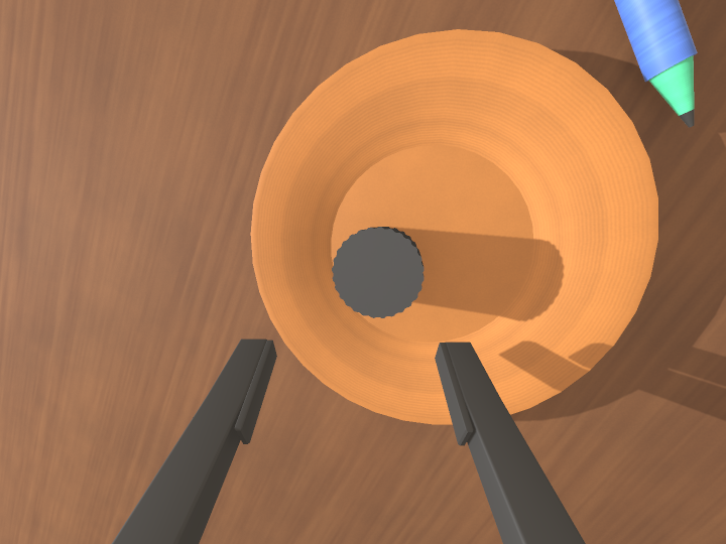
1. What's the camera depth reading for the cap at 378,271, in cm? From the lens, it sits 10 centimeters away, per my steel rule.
10 cm
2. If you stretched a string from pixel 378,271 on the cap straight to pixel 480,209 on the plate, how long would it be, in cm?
Approx. 5.7 cm
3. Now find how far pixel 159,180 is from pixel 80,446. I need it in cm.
Approx. 21.9 cm
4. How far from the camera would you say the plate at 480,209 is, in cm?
Approx. 11.8 cm
